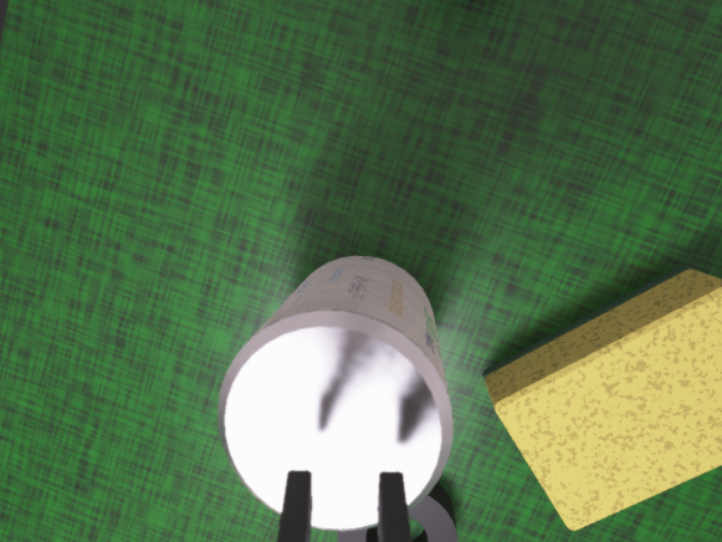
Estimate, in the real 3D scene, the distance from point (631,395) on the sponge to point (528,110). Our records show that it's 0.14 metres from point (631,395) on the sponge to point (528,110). It's 0.14 metres.
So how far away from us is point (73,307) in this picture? It's 0.289 metres away.
